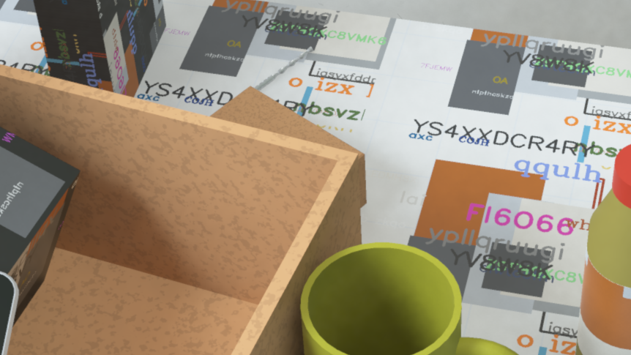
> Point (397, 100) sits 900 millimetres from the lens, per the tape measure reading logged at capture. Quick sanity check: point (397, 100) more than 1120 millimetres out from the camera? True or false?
False
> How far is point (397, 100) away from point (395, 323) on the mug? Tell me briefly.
212 millimetres
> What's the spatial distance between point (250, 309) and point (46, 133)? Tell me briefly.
Straight line: 132 millimetres.
